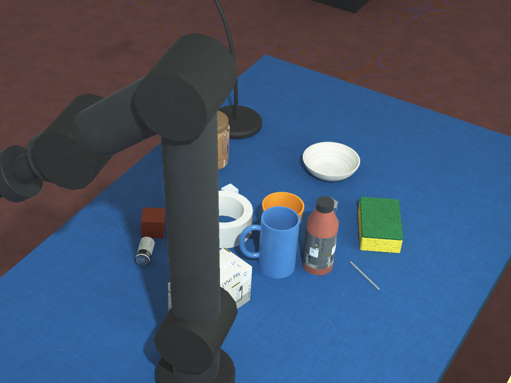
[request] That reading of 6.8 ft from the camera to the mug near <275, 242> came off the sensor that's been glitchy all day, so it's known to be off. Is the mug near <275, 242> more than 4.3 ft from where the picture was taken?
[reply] Yes
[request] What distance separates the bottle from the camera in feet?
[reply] 5.3
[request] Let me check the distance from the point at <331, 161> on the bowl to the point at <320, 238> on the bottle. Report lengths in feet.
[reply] 1.1
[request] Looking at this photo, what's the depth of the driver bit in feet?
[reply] 5.4
